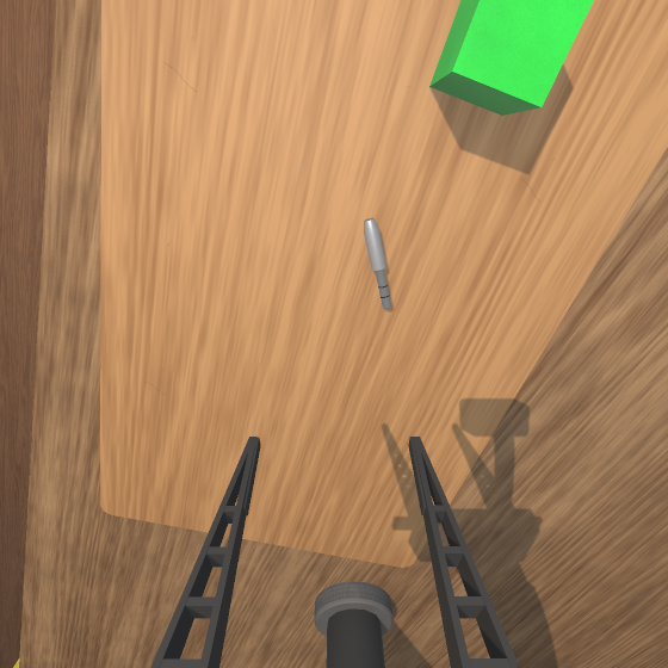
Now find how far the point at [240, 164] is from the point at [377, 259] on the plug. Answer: 10.3 centimeters
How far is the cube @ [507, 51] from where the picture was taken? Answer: 16.5 centimeters
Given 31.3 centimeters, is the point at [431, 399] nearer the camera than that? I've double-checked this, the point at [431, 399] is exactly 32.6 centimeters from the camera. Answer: No
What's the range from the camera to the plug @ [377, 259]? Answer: 26 centimeters
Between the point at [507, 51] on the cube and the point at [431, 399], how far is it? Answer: 24.3 centimeters
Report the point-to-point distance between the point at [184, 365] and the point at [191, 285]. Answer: 7.3 centimeters
